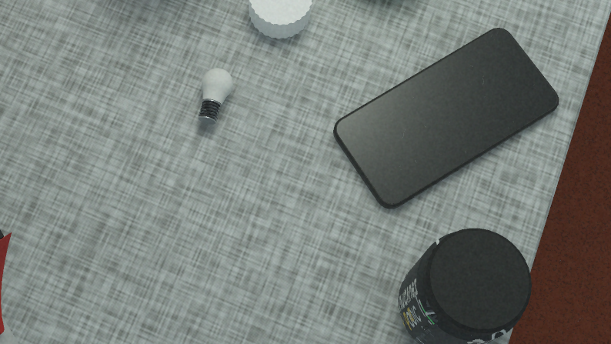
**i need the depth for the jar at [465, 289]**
23.3 inches

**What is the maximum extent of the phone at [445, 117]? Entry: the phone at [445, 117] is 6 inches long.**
6 inches

